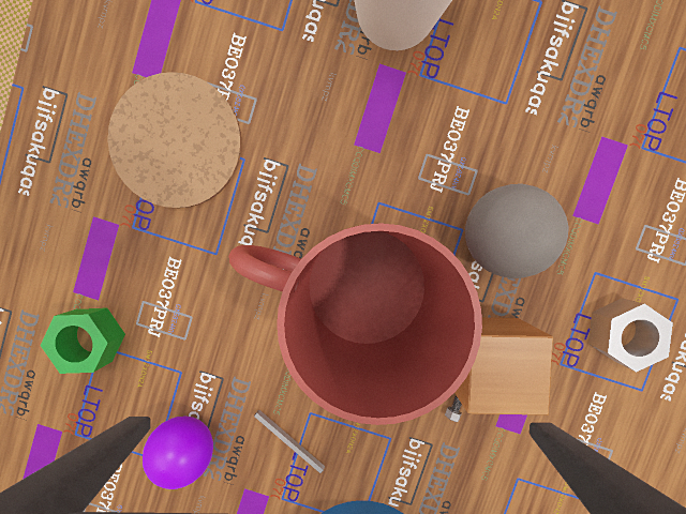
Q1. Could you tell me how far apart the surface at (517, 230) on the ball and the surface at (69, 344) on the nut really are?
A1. 0.294 m

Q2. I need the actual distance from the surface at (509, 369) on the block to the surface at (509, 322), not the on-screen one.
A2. 0.039 m

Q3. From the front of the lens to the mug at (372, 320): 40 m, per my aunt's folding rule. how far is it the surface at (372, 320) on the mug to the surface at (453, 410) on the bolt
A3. 0.084 m

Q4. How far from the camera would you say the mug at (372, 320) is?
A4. It looks closer to 0.263 m, so I'd double-check that 40 m.

